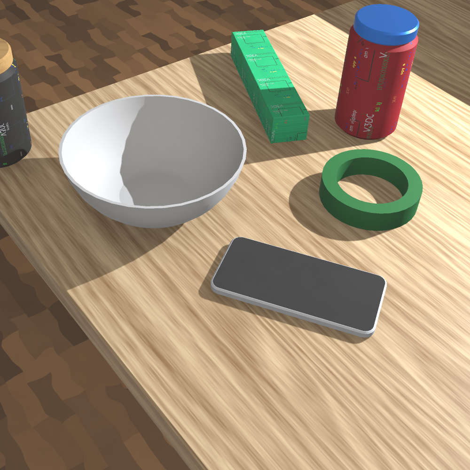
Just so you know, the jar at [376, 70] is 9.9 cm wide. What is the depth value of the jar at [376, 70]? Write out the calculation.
Physical span ≈ 9.9 cm (given)
Edge pixels: (344, 63), (408, 79)
Apparent span = √((408 - 344)² + (79 - 63)²) = 66 px
Focal length ≈ 710 px
Depth = focal length · physical span / apparent span = 710 · 9.9 / 66 = 106.5 cm
